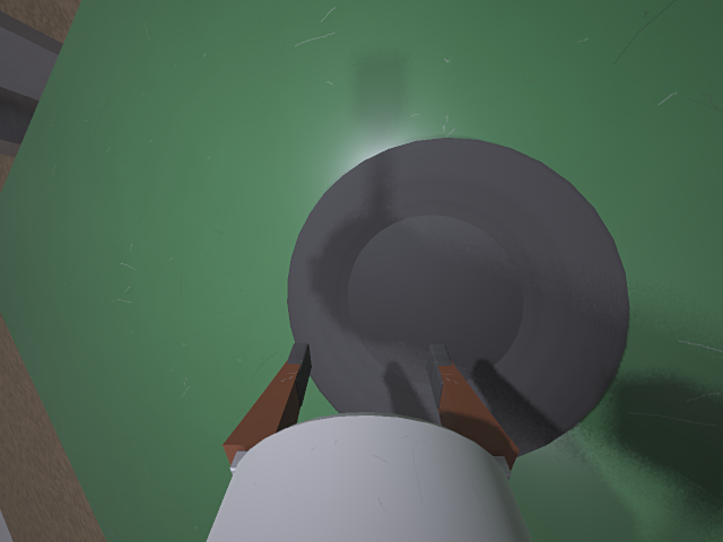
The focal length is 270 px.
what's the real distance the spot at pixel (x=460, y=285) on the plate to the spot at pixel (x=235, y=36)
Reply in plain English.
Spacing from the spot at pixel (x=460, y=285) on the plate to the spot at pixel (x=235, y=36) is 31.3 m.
About 31.3 cm, going by the photo. Is 31.3 m a typo?
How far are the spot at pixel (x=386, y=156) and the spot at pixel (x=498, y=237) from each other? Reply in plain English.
That's roughly 9.8 cm.
